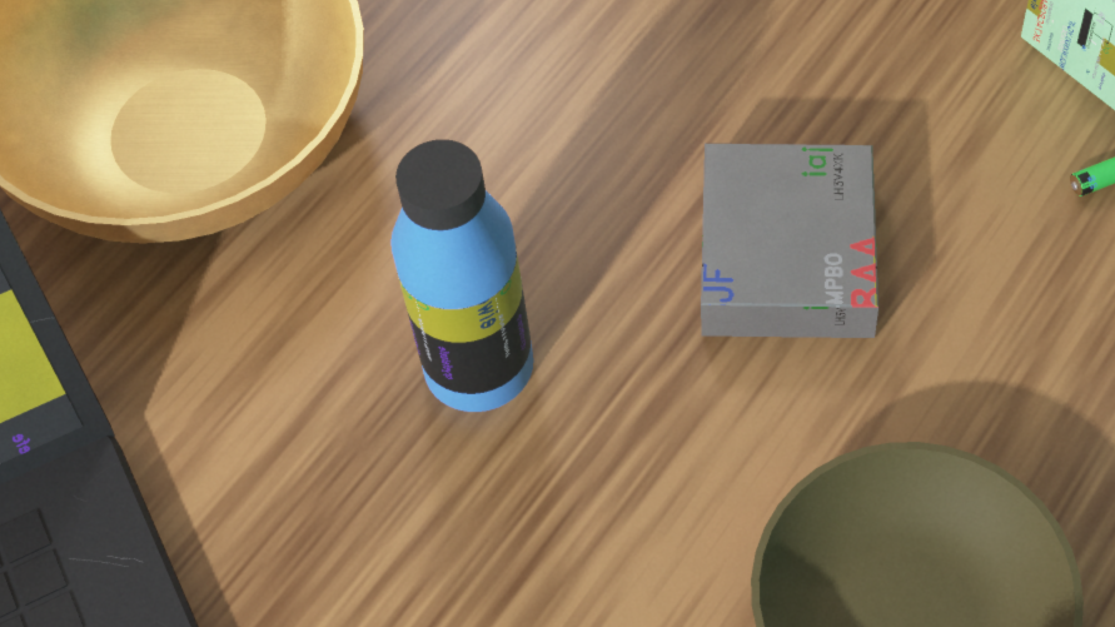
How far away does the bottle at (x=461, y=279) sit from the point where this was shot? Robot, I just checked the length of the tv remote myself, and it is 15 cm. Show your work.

True span ≈ 4.3 cm
Edge pixels: (401, 290), (517, 261)
Span in pixels = √((517 − 401)² + (290 − 261)²) = 120 px
Focal length ≈ 1950 px
Distance = focal length × true span ÷ span in pixels = 1950 × 4.3 ÷ 120 = 69.9 cm
